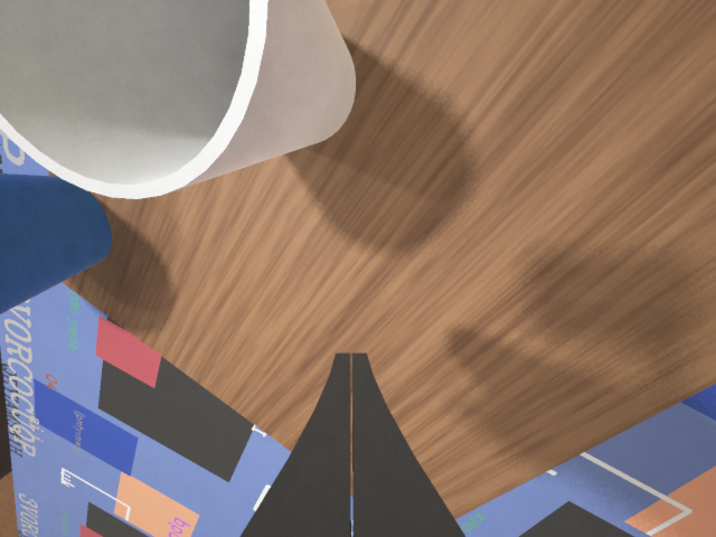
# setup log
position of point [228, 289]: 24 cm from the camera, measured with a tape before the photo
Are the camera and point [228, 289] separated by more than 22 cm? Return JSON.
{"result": true}

